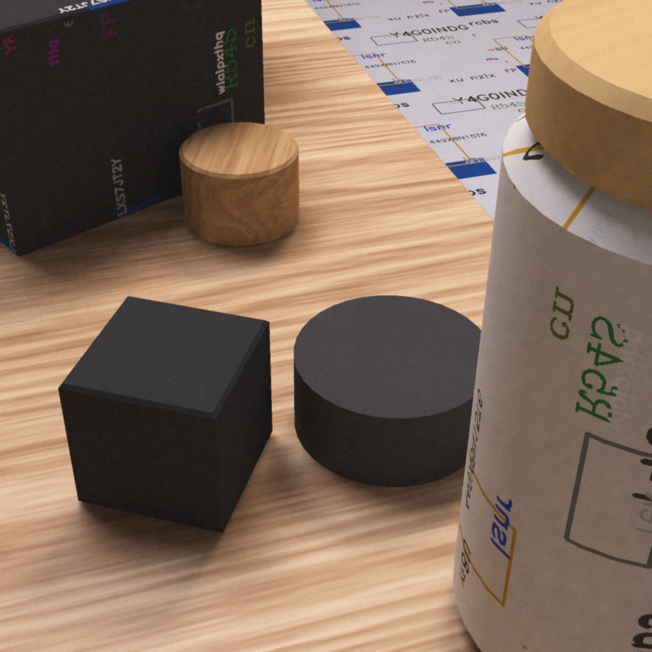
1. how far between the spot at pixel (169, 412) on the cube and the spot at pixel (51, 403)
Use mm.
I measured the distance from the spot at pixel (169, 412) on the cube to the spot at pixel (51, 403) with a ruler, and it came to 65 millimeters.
It's 65 millimeters.
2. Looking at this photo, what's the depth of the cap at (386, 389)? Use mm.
Depth: 246 millimeters.
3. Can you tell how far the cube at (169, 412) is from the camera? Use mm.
The depth is 220 millimeters.
